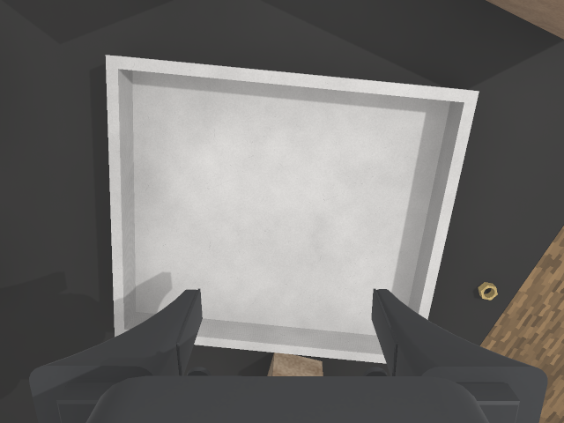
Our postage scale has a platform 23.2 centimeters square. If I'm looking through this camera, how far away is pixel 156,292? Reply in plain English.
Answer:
The depth of pixel 156,292 is 28.8 centimeters.
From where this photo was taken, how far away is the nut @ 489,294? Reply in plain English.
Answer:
The nut @ 489,294 has a depth from the camera of 28.2 centimeters.
